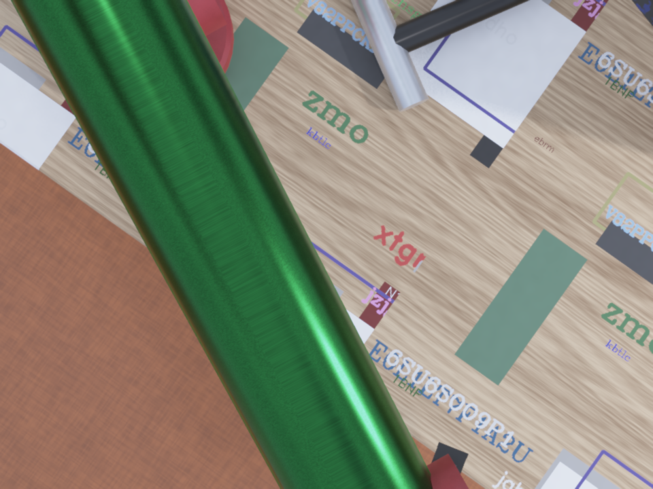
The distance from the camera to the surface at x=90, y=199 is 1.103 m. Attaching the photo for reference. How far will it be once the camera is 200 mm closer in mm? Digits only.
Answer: 903
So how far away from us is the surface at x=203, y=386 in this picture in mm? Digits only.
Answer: 1856
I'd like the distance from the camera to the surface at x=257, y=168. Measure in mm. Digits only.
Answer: 655
